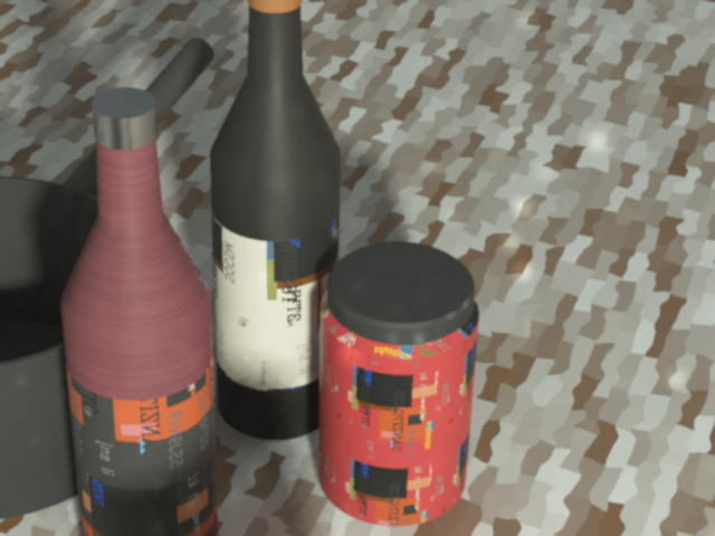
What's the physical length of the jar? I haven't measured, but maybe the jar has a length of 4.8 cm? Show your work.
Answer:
Distance from the camera: about 100.3 cm
Endpoints: (394, 526), (401, 241)
Span in pixels = sqrt((401 - 394)^2 + (526 - 241)^2) = 285 px
Focal length: about 1740 px
Actual span = distance from the camera * span in pixels / focal length = 100.3 * 285 / 1740 = 16.4 cm
